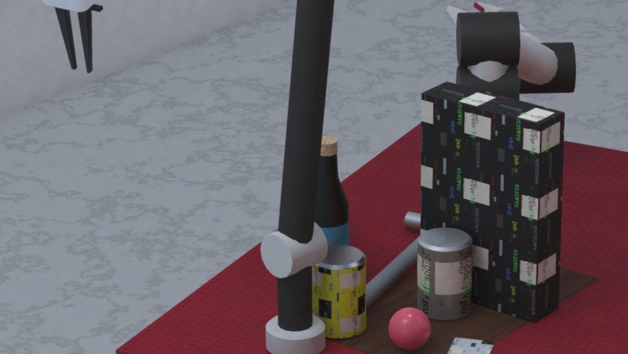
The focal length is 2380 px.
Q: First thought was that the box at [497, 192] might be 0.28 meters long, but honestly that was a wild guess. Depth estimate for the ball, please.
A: ~3.12 meters
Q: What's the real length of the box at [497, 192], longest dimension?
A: ~0.3 meters
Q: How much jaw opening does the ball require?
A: ~0.05 meters
